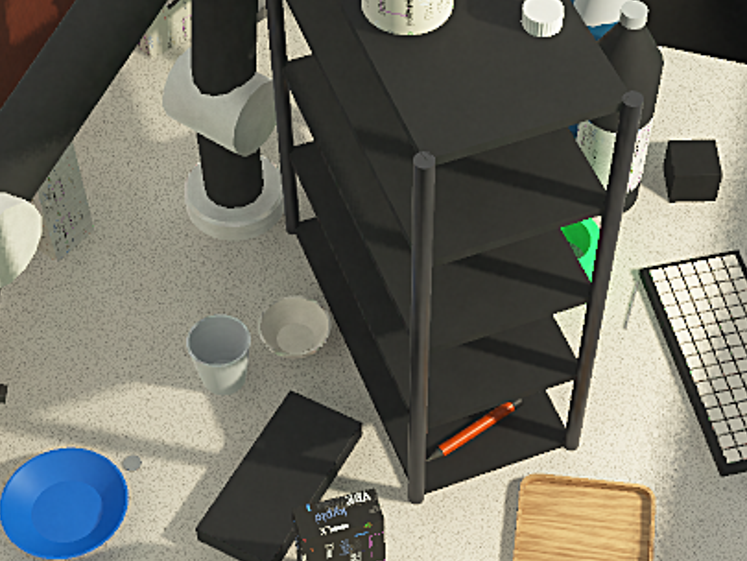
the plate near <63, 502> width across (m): 0.14
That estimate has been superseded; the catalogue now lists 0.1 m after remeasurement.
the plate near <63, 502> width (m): 0.1
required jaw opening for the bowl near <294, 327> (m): 0.06
